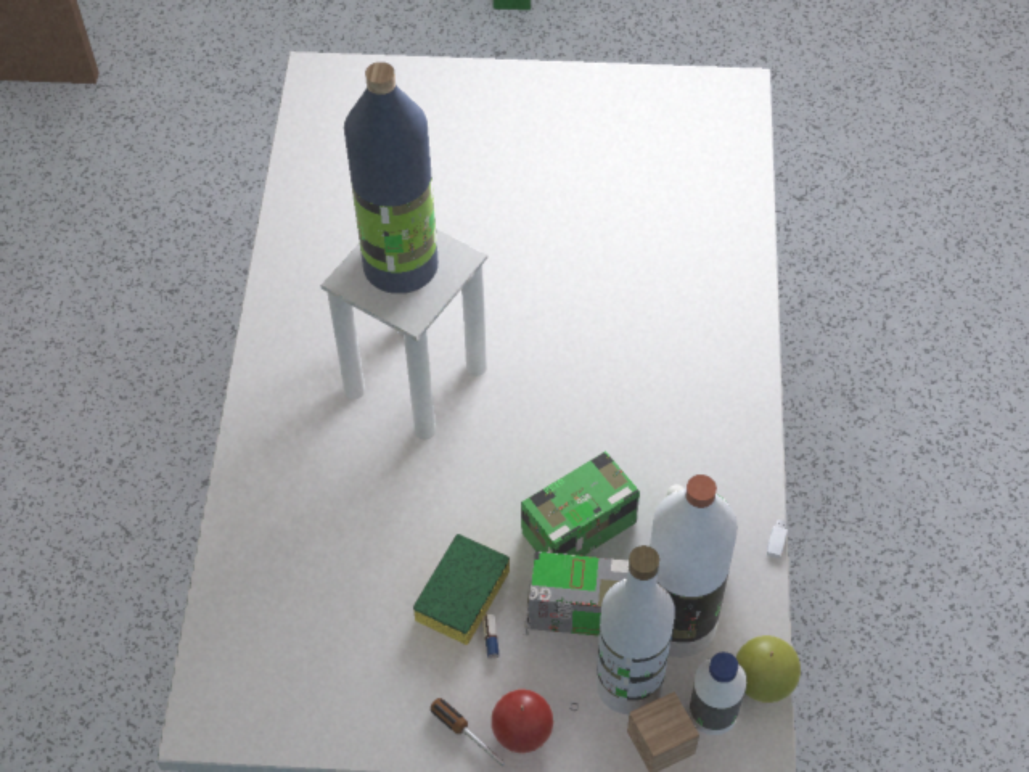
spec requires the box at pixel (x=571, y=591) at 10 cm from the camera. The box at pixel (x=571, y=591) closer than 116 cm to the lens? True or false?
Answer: False
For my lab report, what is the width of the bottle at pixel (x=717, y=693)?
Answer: Approx. 5 cm
